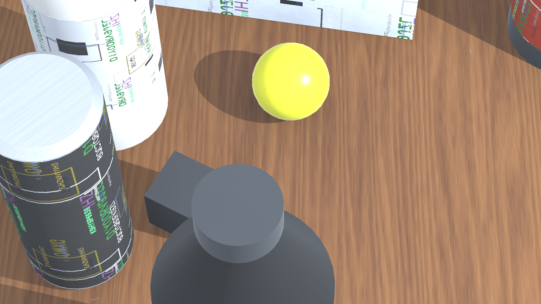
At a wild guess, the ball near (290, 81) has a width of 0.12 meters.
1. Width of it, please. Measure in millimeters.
39 mm
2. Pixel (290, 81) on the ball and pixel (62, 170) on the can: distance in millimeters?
157 mm
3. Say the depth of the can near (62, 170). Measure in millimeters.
530 mm
